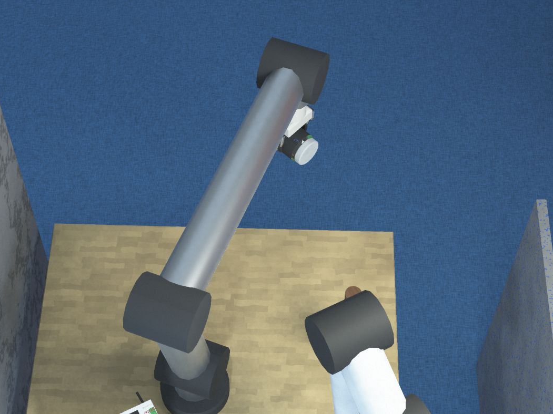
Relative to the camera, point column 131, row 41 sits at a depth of 3.54 m.
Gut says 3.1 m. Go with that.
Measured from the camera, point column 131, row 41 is 3.54 m away.
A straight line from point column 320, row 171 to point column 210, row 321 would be 1.07 m long.
